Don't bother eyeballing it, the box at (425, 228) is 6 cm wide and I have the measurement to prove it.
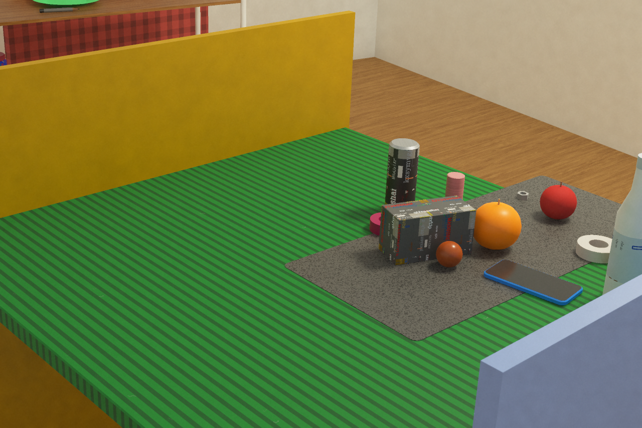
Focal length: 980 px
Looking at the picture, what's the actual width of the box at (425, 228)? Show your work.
True span: about 6.0 cm (given)
There's nothing to calculate: the width is 6.0 cm.
